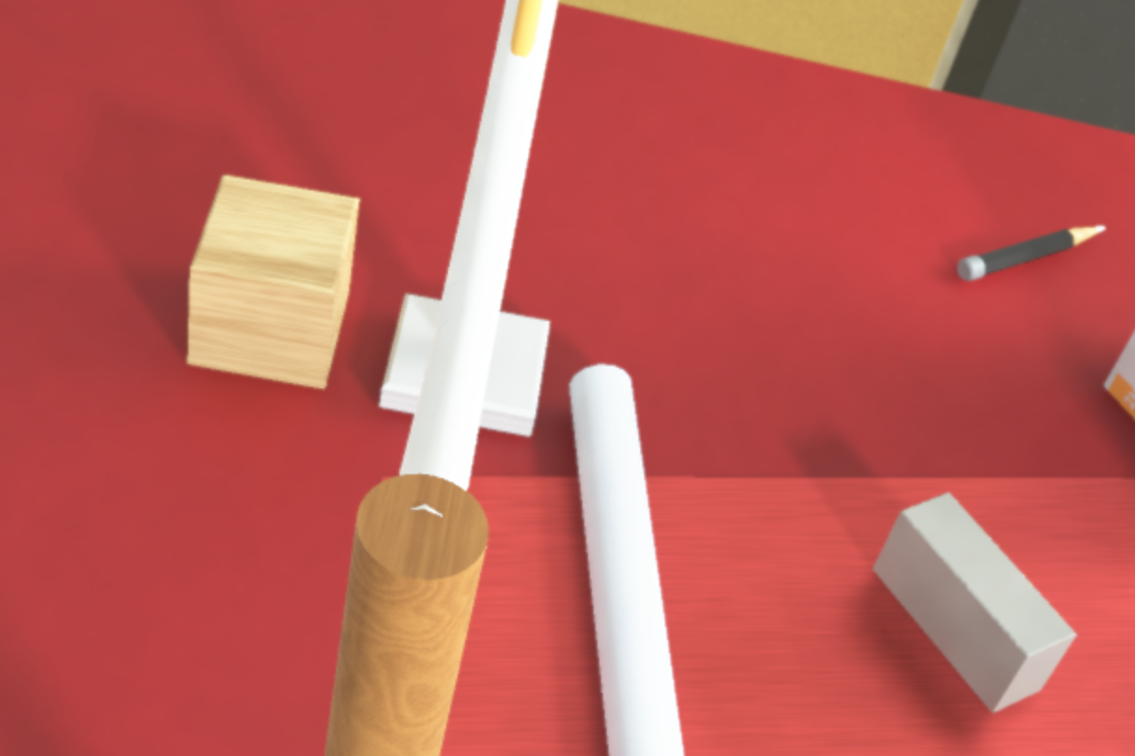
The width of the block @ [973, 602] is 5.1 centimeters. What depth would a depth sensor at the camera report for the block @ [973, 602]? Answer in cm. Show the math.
Real span ≈ 5.1 cm (as stated)
Edge pixels: (928, 636), (1013, 565)
Span in the image = √((1013 − 928)² + (636 − 565)²) = 111 px
Focal length ≈ 1750 px
Depth = focal length × real span / span in the image = 1750 × 5.1 / 111 = 80.4 cm
